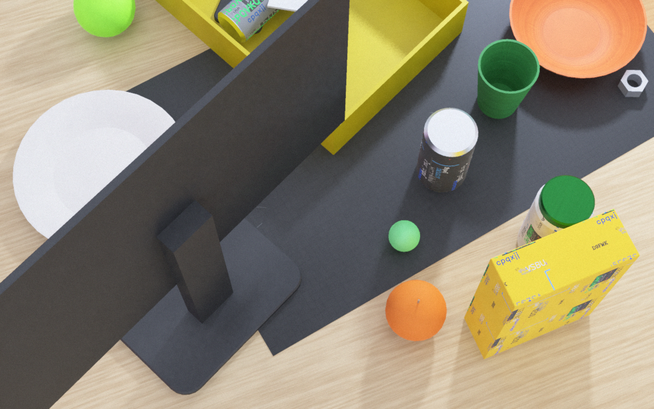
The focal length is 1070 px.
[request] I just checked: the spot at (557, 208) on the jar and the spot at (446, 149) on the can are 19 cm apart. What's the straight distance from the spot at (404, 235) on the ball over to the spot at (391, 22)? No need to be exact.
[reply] 42 cm
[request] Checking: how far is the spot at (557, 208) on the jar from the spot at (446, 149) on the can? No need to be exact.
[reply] 19 cm
